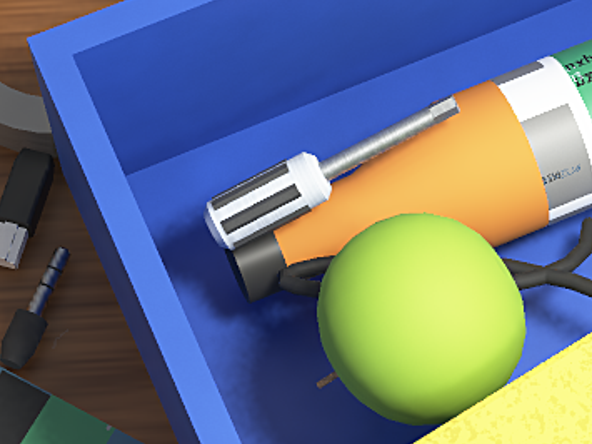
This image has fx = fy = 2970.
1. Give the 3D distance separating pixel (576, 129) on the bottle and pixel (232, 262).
Roughly 0.138 meters.
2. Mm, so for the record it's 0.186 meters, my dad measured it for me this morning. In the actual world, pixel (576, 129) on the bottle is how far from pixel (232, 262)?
0.186 meters.
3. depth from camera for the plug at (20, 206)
Roughly 1.548 meters.
